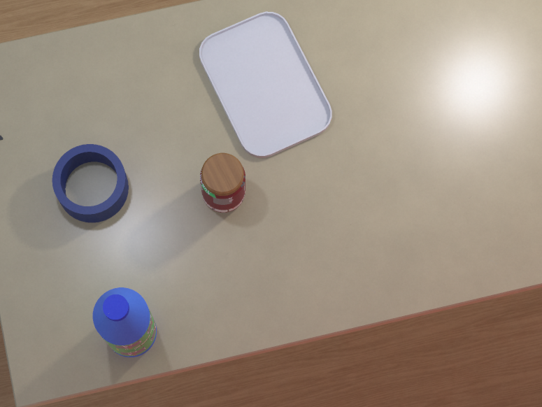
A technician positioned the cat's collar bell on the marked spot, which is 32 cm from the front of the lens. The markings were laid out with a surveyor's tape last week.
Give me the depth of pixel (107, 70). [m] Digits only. 1.66
